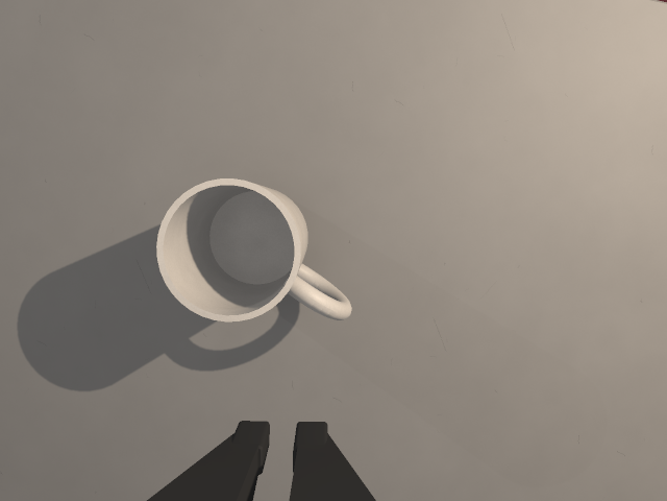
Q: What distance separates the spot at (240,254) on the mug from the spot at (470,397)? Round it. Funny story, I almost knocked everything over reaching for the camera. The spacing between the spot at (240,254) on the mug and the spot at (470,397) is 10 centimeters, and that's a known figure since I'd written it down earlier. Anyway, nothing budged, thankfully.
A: You said it's 10 centimeters.
